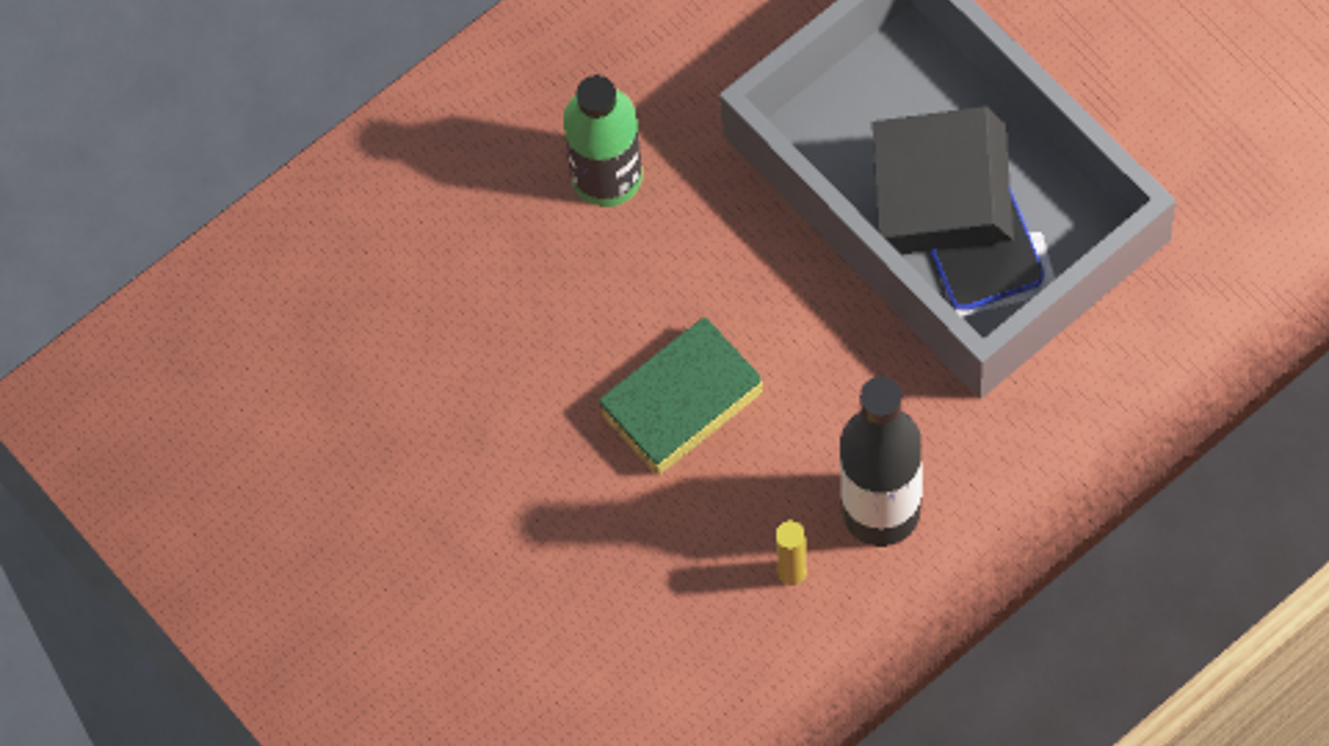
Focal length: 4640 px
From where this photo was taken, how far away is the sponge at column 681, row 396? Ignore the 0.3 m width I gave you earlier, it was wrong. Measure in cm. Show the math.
Real size ~ 7.3 cm
Edge pixels: (653, 359), (711, 433)
Size in the image = sqrt((711 - 653)**2 + (433 - 359)**2) = 94 px
Depth = focal length * real size / size in the image = 4640 * 7.3 / 94 = 360.3 cm
